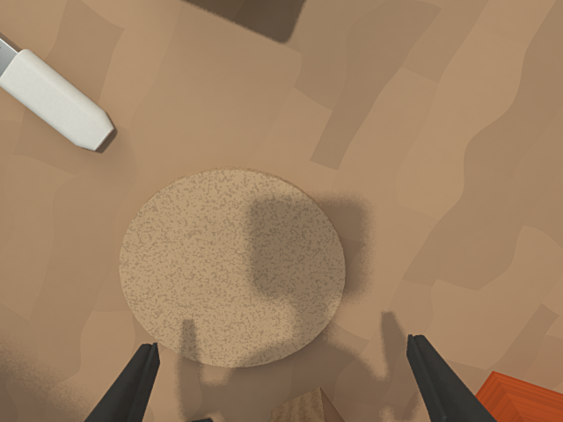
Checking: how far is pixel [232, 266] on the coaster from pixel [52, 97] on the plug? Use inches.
3.6
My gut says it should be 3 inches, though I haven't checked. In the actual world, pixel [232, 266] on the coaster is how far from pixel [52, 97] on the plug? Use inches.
3.6
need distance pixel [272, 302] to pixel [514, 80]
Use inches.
4.9
